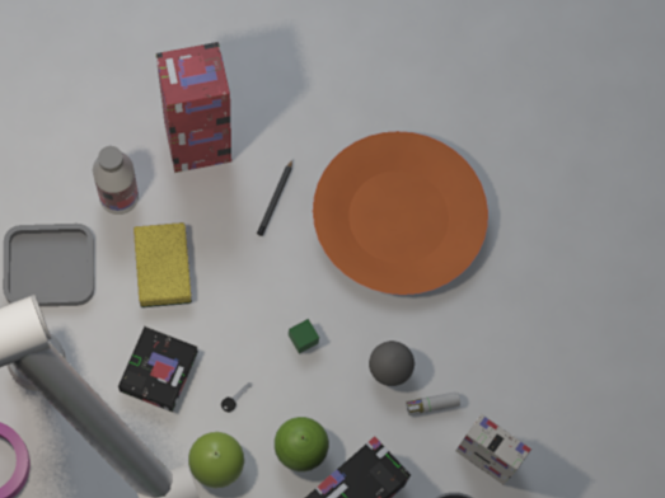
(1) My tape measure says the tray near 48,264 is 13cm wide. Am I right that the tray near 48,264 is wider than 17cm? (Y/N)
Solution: N
